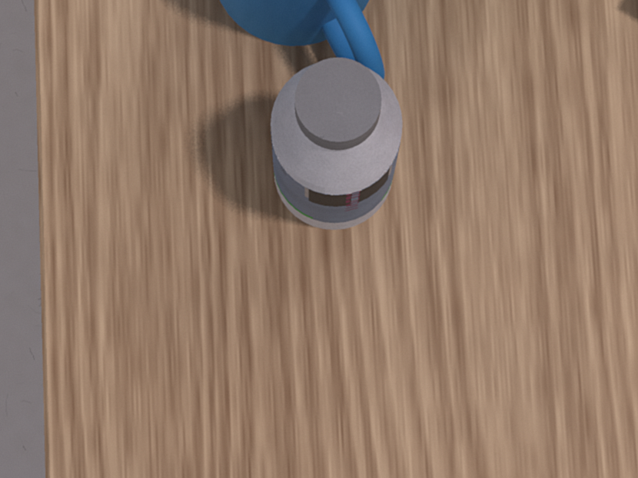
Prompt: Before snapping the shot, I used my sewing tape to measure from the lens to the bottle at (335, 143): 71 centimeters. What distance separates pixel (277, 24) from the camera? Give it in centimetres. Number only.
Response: 81

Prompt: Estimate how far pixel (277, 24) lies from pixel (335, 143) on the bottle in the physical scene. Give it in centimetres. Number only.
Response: 11

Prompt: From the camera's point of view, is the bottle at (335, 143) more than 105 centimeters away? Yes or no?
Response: No.

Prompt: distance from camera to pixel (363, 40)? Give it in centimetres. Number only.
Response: 76

